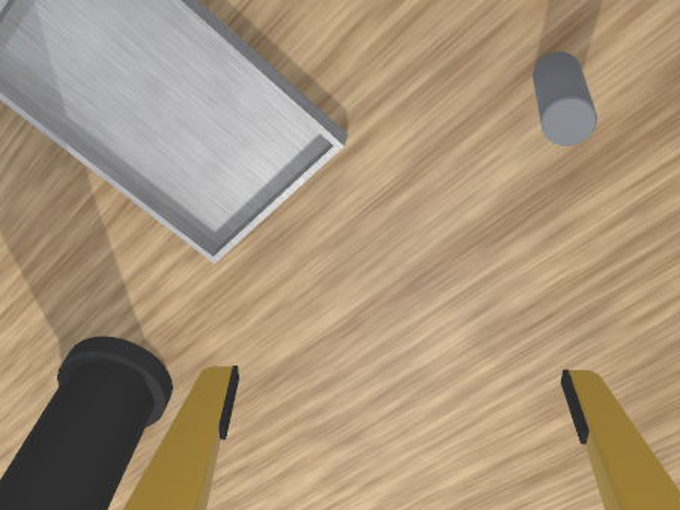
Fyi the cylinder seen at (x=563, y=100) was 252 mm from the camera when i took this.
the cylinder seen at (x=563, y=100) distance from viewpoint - 252 mm
